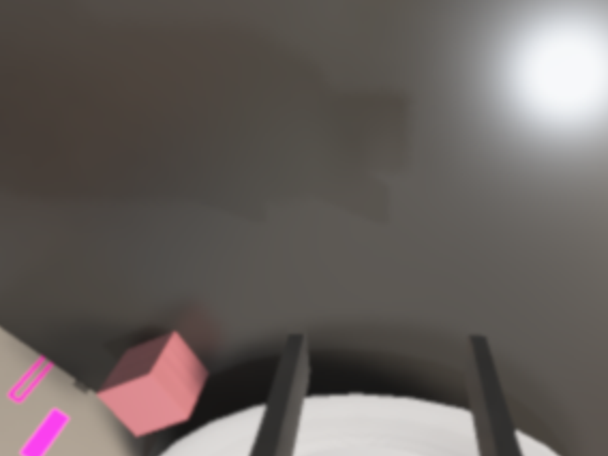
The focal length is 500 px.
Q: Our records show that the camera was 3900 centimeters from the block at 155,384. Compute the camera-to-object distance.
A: It looks closer to 17.4 centimeters, so I'd double-check that 3900 centimeters.
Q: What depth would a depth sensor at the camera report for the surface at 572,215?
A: 14.6 centimeters.
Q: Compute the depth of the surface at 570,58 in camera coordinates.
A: 12.6 centimeters.
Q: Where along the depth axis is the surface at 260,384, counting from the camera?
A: 19.8 centimeters.
